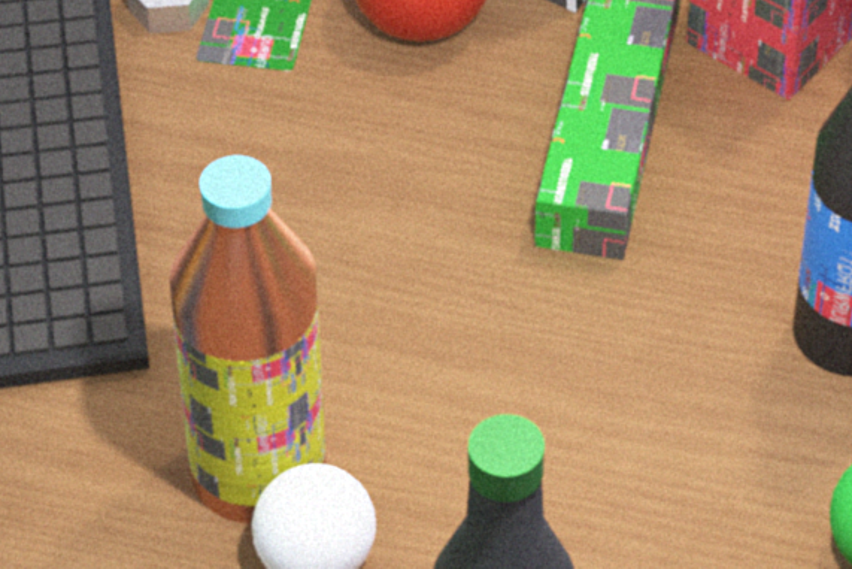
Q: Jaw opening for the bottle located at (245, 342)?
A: 0.06m
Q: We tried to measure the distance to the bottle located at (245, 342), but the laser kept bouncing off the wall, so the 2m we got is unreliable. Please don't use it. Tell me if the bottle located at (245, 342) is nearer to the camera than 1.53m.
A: yes
